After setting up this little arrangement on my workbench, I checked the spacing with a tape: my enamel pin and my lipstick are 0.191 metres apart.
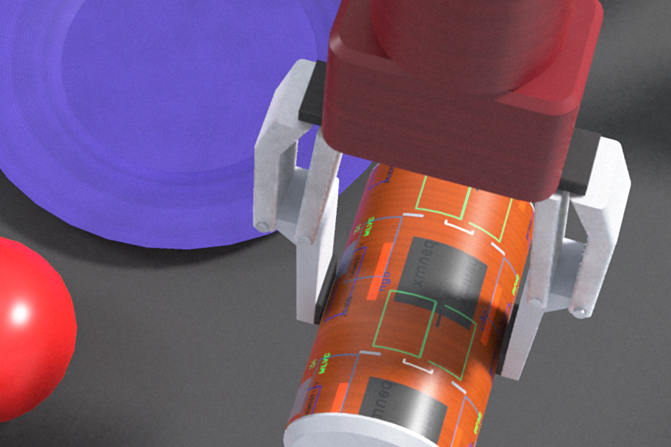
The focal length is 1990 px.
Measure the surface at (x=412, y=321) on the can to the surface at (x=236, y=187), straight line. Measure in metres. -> Around 0.268 metres
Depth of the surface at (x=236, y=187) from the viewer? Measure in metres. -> Around 0.946 metres
